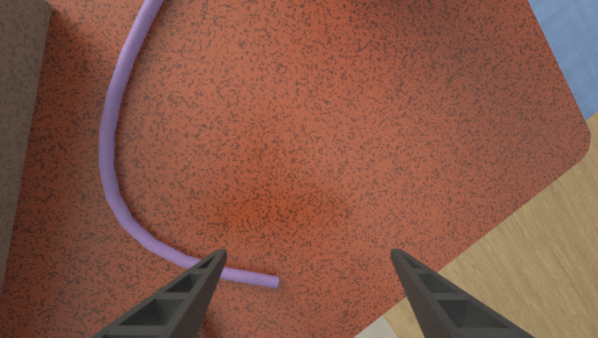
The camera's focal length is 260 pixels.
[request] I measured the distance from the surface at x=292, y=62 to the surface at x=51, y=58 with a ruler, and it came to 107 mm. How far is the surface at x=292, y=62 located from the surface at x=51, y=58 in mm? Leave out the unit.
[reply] 107
